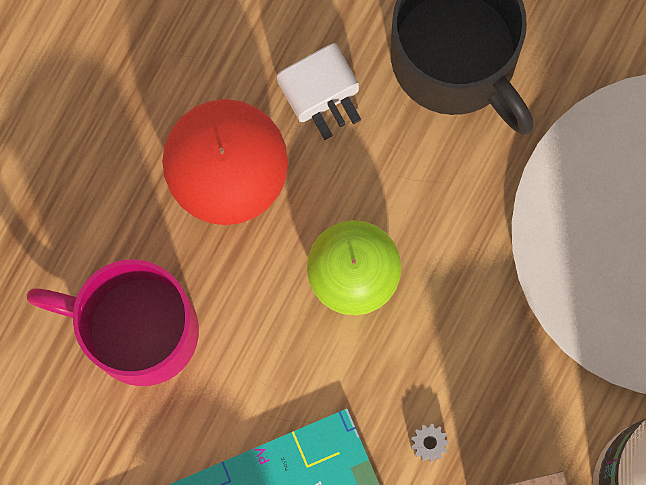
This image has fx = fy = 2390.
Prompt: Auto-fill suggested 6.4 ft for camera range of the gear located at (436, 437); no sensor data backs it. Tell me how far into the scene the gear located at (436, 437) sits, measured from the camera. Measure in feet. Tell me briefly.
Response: In camera coordinates, the gear located at (436, 437) has a depth of 5.1 ft.

